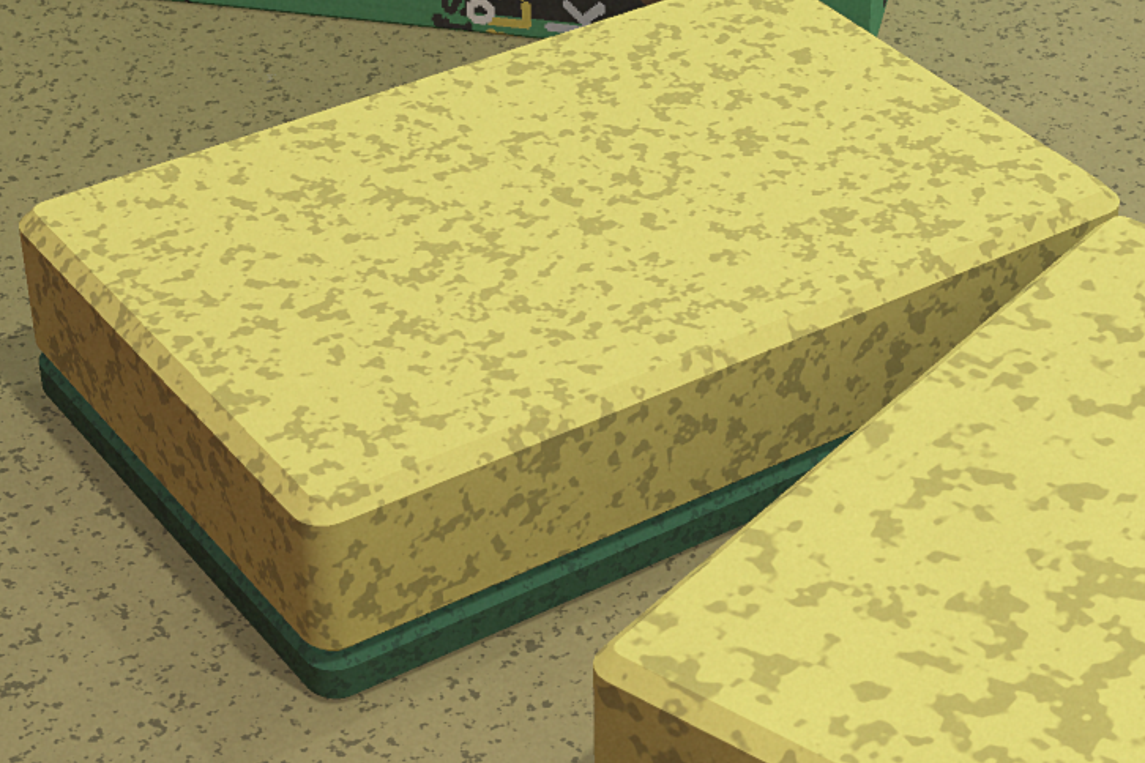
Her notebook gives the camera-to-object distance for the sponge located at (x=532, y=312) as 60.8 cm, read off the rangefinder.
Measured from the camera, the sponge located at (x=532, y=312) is 60.8 cm away.
